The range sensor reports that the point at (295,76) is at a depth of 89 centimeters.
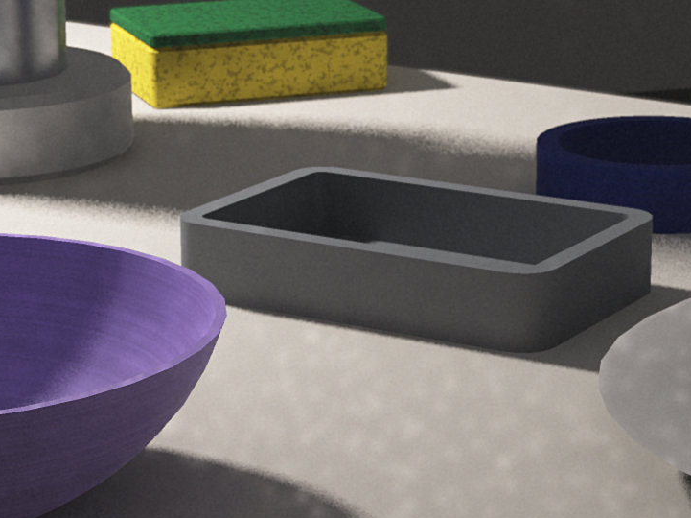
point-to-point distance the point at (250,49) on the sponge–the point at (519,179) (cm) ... 14
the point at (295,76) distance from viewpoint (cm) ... 89
